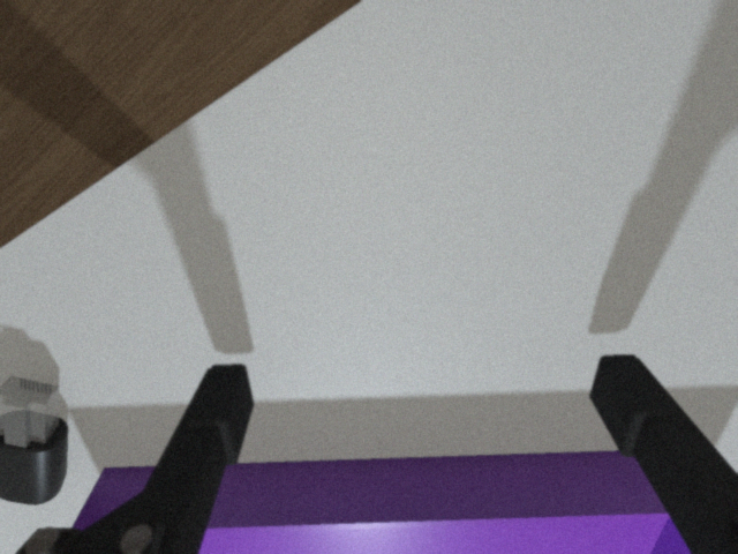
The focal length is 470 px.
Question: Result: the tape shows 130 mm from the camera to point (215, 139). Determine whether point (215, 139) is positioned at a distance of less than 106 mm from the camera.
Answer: No.

